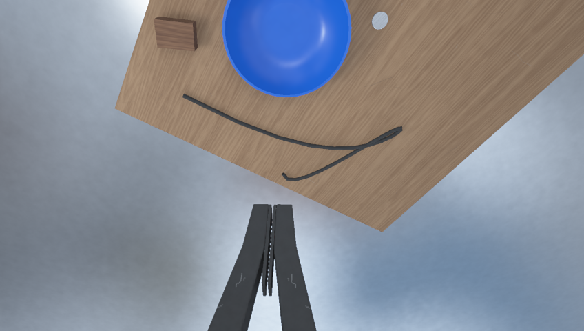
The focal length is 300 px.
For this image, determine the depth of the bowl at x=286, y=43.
Roughly 390 mm from the viewpoint.
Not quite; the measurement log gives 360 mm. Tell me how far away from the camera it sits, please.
It's 360 mm away.
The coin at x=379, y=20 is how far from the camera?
That's 351 mm.
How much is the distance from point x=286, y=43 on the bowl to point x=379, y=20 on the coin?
111 mm
